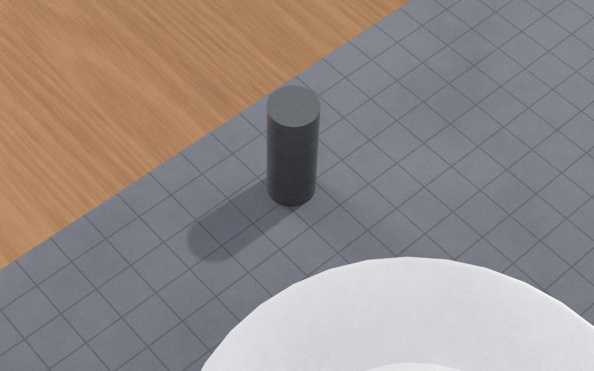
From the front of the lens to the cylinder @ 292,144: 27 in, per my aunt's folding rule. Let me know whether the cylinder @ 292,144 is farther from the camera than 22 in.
yes
